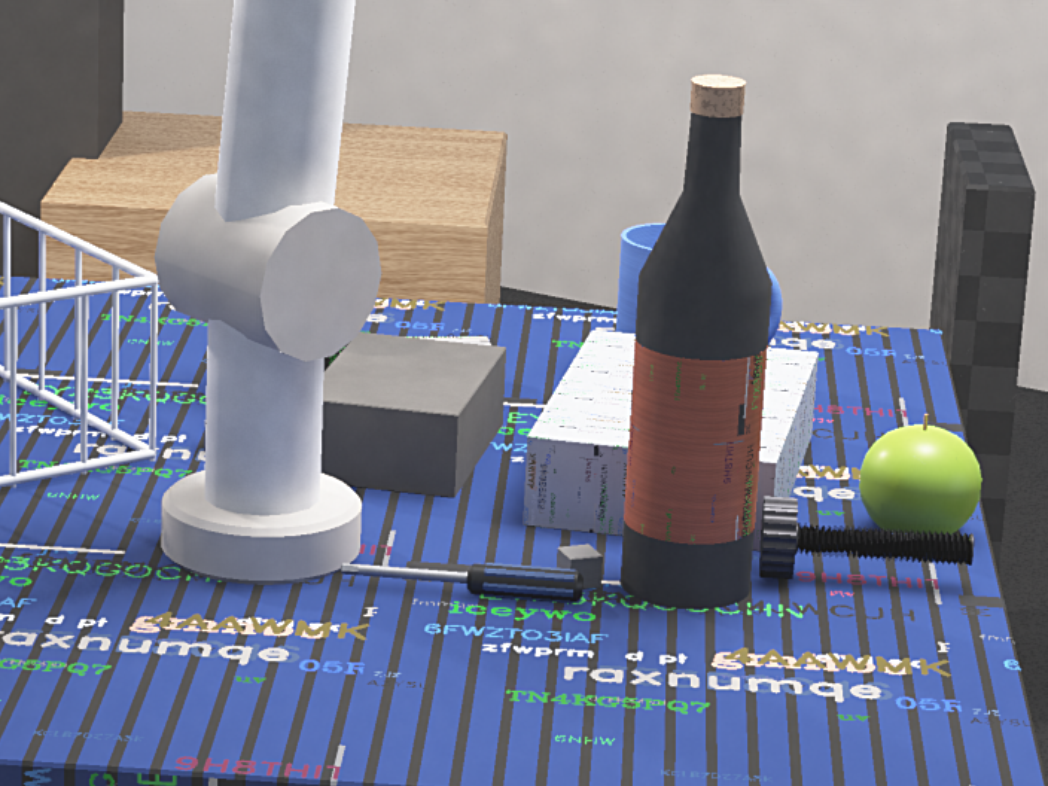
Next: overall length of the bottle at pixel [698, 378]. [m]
0.31 m.
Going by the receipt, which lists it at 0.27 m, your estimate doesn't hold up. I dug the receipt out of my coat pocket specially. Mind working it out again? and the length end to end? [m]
0.27 m.
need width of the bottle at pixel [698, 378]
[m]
0.07 m.
